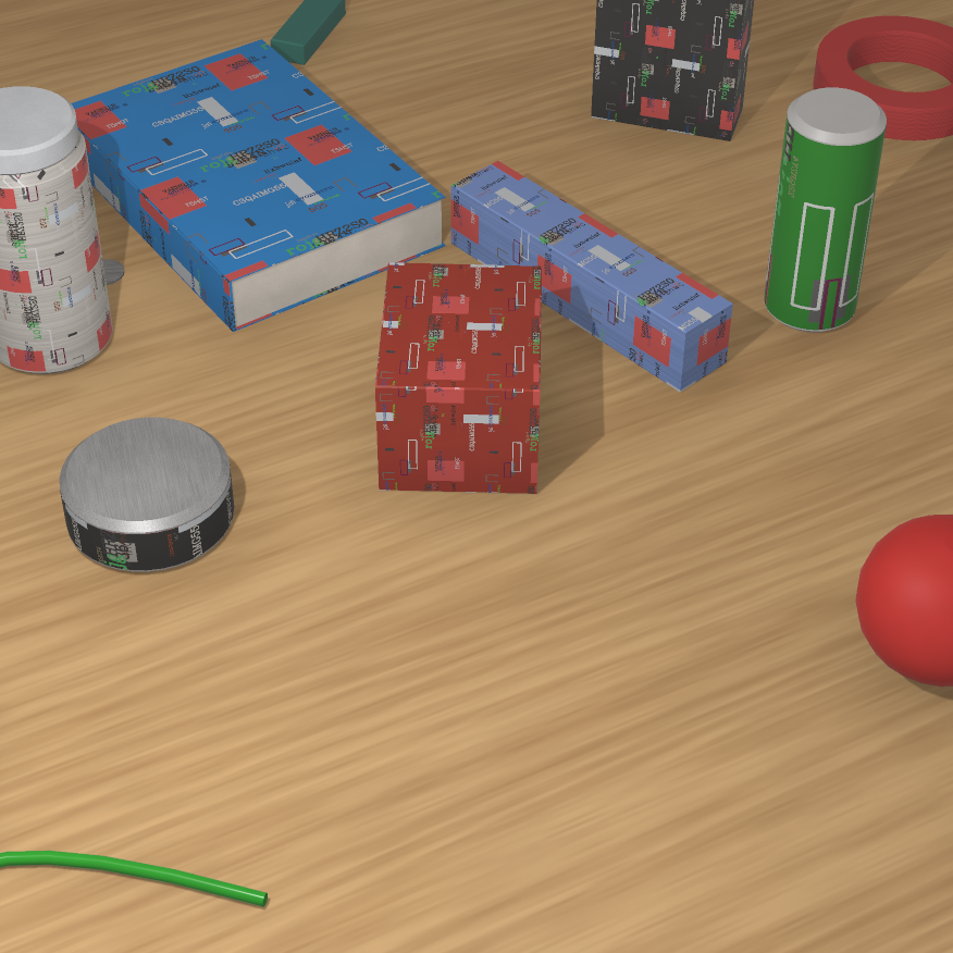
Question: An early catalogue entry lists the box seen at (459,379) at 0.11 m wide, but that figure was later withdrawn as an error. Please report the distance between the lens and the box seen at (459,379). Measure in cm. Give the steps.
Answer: Physical size ~ 8.2 cm
Edges: (377, 376), (540, 380)
Size in pixels = sqrt((540 - 377)**2 + (380 - 376)**2) = 163 px
Focal length ~ 2060 px
Depth = focal length * physical size / size in pixels = 2060 * 8.2 / 163 = 103.6 cm
